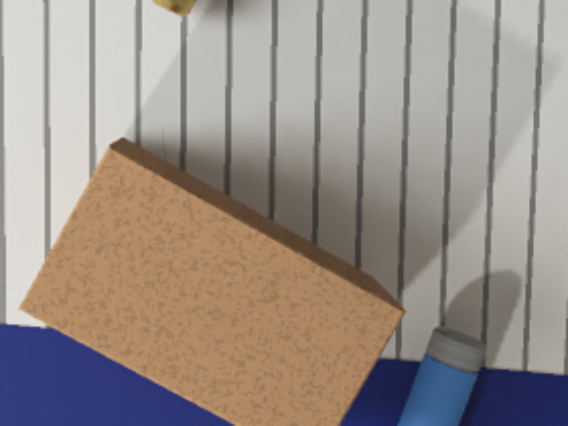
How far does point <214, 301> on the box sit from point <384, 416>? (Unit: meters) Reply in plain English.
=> The straight-line distance between point <214, 301> on the box and point <384, 416> is 0.093 m.
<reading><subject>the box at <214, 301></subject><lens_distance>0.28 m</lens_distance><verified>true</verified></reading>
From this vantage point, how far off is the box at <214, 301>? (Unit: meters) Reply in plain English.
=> The distance from the camera to the box at <214, 301> is 0.28 m.
